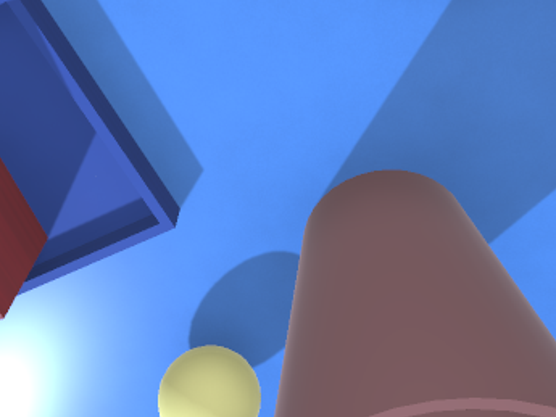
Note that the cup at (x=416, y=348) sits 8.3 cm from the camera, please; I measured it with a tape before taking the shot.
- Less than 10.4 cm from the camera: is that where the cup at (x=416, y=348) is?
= yep
